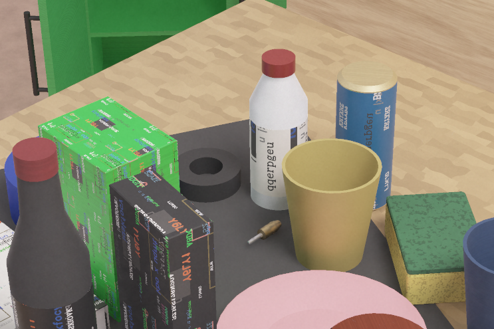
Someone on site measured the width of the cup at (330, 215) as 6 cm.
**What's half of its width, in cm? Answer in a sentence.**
Going by the figure you gave, it's 3 cm.

